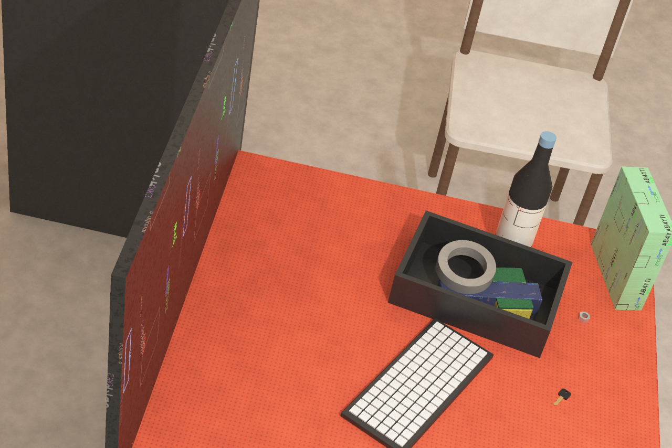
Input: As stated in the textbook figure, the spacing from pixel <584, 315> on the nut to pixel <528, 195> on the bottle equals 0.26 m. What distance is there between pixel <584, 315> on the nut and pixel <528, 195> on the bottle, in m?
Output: 0.26
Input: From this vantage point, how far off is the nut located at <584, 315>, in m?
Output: 2.4
